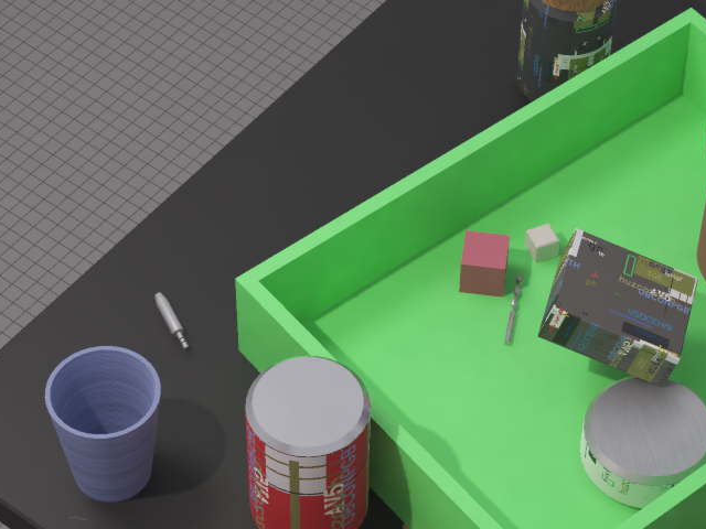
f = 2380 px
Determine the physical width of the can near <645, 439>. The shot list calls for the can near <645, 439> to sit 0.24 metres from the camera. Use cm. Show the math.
Depth ≈ 150.4 cm
Edge pixels: (587, 473), (698, 395)
Apparent span = √((698 - 587)² + (473 - 395)²) = 136 px
Physical span = depth · apparent span / focal length = 150.4 · 136 / 2380 = 8.6 cm
